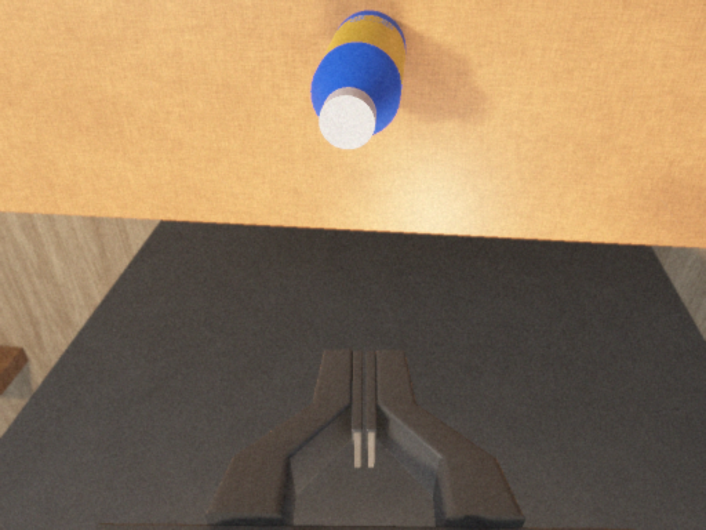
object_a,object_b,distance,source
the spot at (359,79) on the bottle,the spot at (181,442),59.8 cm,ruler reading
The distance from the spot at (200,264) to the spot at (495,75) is 78 cm.
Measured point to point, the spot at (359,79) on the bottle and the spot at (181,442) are 59.8 cm apart.
